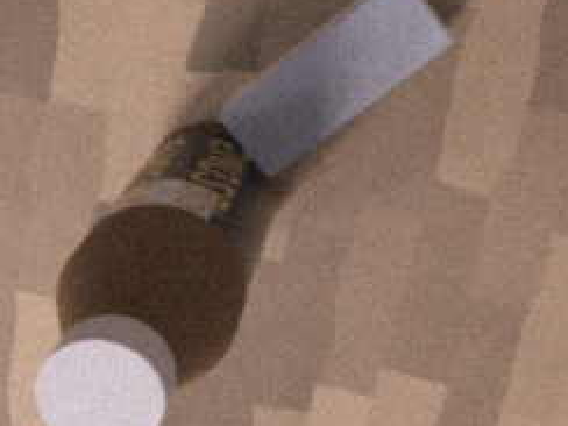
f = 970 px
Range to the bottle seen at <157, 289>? 9.9 inches
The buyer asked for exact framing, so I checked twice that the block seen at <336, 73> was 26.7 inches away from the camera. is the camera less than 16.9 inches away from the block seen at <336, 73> No
